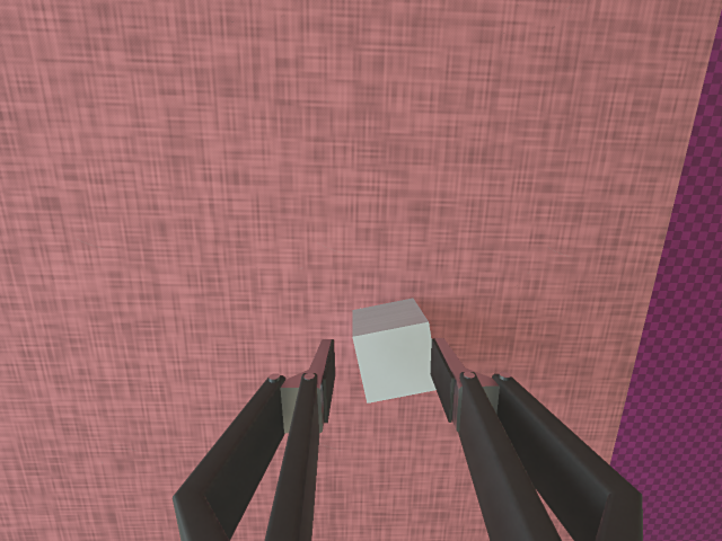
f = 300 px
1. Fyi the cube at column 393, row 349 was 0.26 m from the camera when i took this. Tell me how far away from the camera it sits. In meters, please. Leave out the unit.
0.26
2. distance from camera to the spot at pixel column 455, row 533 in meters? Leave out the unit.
0.394
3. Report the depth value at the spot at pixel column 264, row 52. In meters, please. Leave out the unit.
0.267
